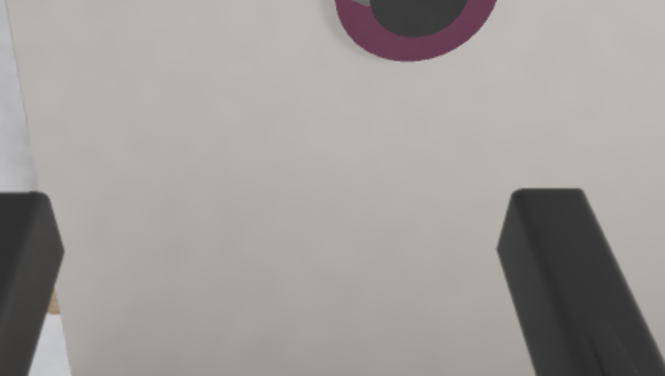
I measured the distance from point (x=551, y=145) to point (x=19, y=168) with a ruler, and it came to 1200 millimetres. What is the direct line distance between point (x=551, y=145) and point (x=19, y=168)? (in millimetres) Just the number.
1200
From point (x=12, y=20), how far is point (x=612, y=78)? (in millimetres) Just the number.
294
